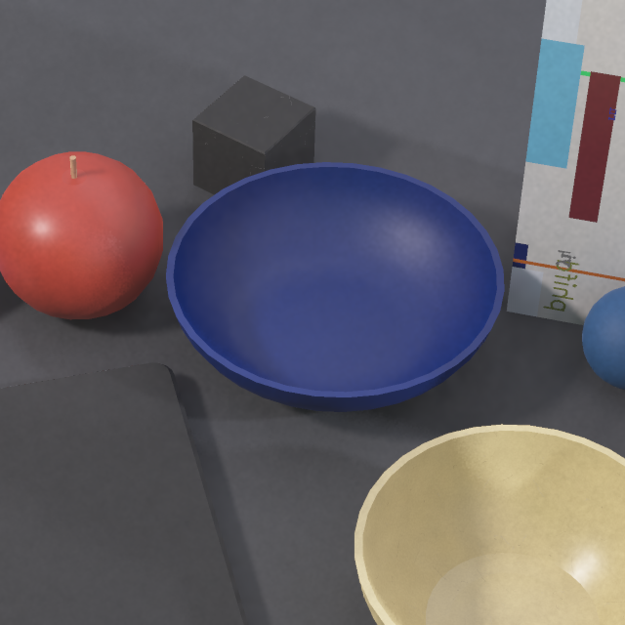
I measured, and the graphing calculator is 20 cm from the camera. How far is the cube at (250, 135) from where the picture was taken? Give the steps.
Actual size ≈ 5.6 cm
Edges: (194, 146), (314, 107)
Apparent size = √((314 - 194)² + (146 - 107)²) = 126 px
Focal length ≈ 2130 px
Depth = focal length × actual size / apparent size = 2130 × 5.6 / 126 = 94.7 cm
